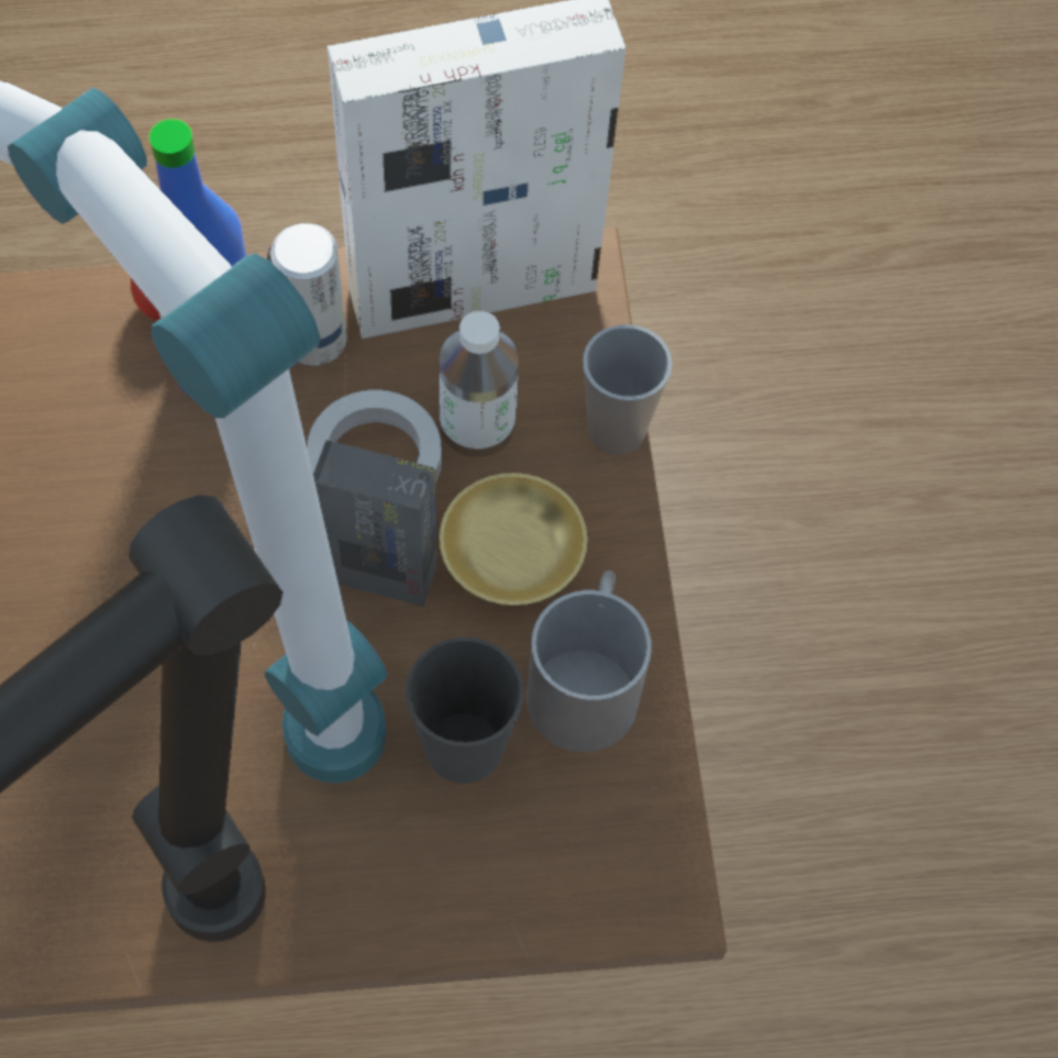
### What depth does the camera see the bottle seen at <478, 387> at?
4.7 feet.

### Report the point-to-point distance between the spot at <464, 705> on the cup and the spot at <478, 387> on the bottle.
0.8 feet.

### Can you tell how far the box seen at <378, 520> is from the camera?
4.4 feet.

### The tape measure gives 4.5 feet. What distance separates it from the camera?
4.5 feet.

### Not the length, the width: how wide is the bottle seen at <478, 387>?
0.2 feet.

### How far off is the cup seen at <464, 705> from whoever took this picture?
4.7 feet.

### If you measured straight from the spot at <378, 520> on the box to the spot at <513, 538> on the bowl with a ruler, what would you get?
0.6 feet.

